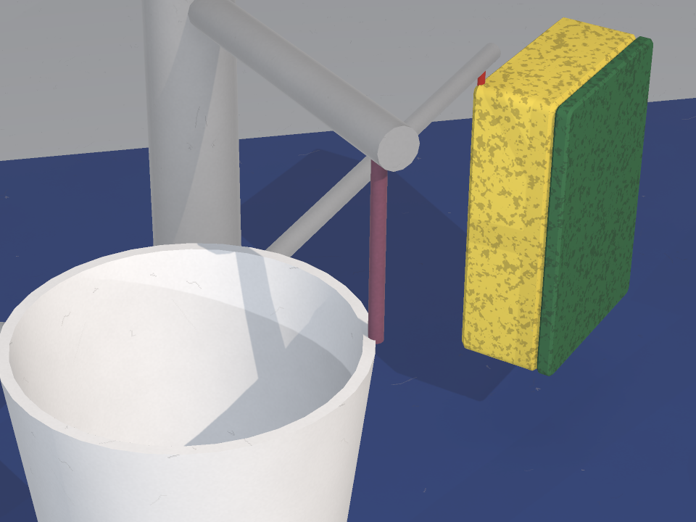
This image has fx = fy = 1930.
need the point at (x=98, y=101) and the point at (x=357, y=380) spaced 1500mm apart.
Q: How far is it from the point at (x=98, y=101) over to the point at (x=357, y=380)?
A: 2153mm
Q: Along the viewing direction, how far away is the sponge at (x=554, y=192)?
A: 687mm
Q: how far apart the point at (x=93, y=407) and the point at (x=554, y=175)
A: 245mm
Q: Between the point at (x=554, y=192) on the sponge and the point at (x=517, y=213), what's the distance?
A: 19mm
